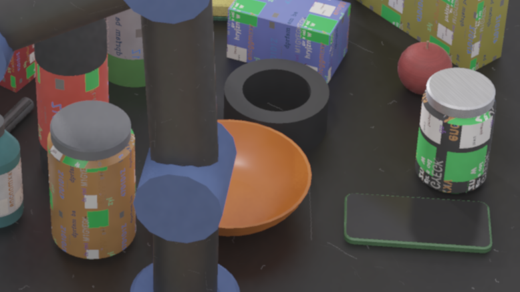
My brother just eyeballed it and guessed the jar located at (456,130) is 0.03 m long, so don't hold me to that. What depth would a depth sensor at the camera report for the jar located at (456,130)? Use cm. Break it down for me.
True size ≈ 13.3 cm
Opposite edges: (447, 192), (464, 68)
Apparent size = √((464 - 447)² + (192 - 68)²) = 125 px
Focal length ≈ 1730 px
Depth = focal length × true size / apparent size = 1730 × 13.3 / 125 = 184.1 cm
